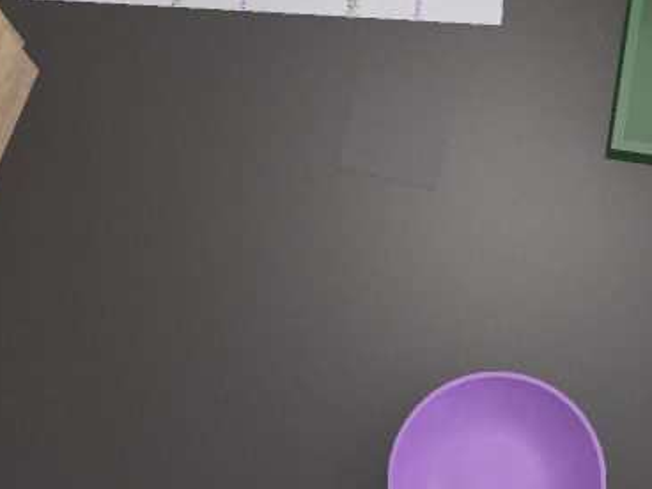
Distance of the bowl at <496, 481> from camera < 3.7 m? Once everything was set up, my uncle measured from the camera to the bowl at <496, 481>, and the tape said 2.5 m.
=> Yes.
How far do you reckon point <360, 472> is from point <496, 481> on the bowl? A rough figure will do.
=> Approximately 0.1 m.
